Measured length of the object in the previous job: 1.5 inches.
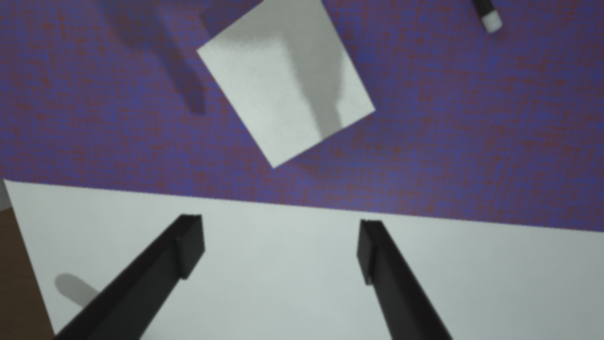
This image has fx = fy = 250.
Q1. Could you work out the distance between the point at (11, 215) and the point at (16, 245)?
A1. A string stretched from the point at (11, 215) to the point at (16, 245) would measure 7.1 inches.

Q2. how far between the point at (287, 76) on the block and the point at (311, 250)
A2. The point at (287, 76) on the block and the point at (311, 250) are 5.3 inches apart.

